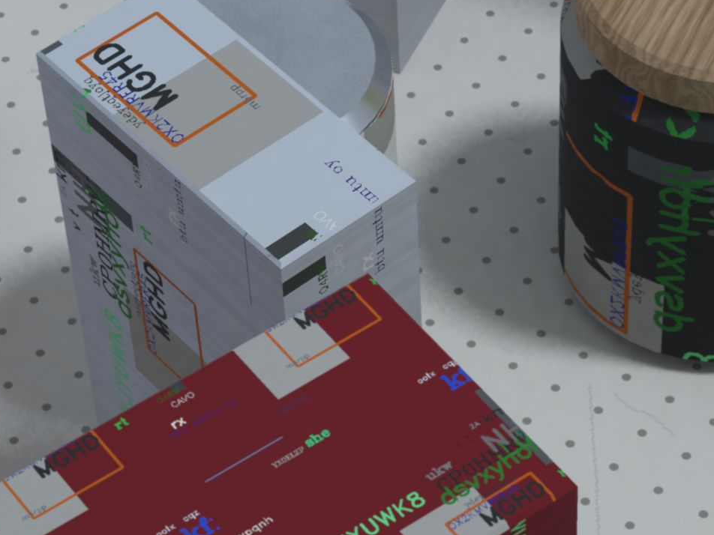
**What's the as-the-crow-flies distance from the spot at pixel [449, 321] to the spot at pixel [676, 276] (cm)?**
7.4

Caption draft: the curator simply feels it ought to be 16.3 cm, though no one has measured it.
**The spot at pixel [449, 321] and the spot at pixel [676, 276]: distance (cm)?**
7.4

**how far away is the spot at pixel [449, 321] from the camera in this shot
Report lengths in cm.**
85.4

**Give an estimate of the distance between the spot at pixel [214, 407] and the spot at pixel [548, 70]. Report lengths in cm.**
44.3

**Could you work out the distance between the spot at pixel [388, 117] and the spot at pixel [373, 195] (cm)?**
11.6

